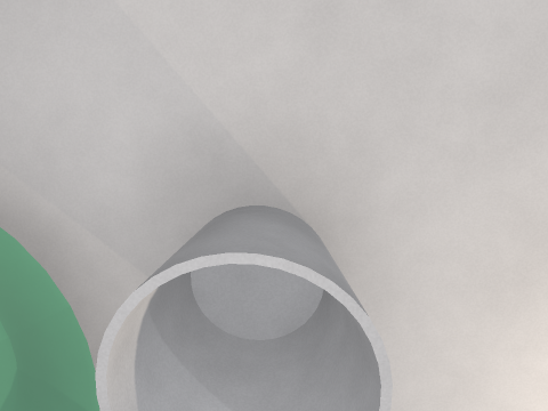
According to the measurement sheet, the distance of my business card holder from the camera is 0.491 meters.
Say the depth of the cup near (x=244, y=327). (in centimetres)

26 centimetres.

